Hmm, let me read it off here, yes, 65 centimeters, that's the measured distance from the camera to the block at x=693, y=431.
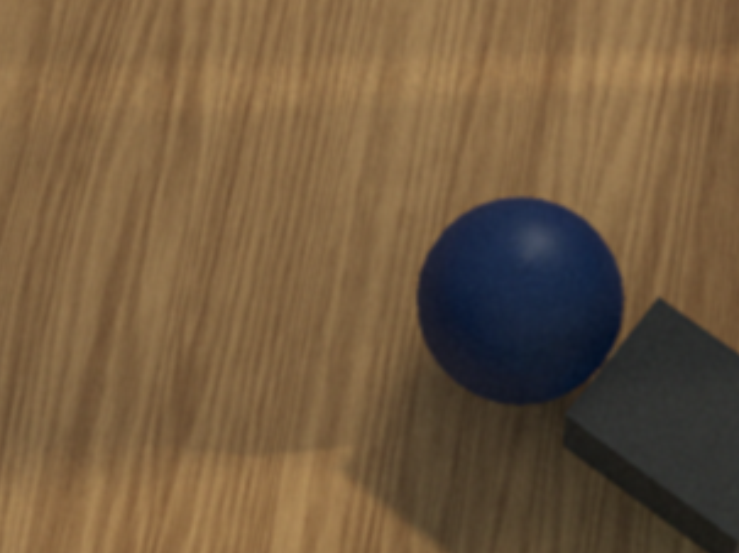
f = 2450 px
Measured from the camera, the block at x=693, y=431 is 65 centimeters away.
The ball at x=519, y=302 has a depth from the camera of 63.8 centimeters.
